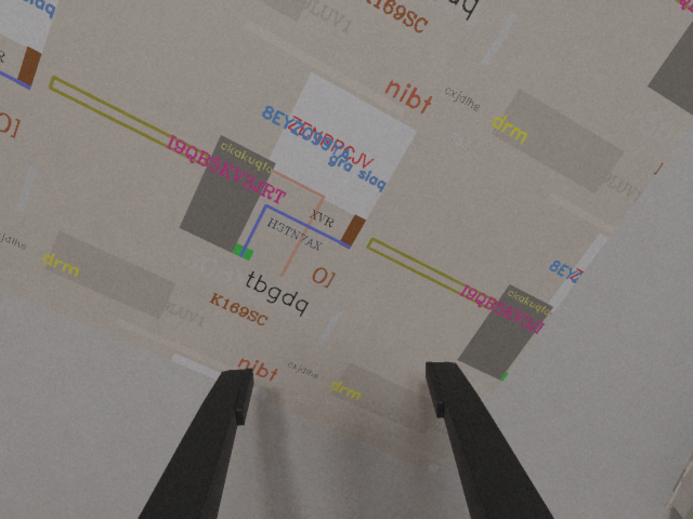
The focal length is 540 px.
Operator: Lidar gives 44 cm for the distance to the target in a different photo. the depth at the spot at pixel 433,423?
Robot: ~19.3 cm.
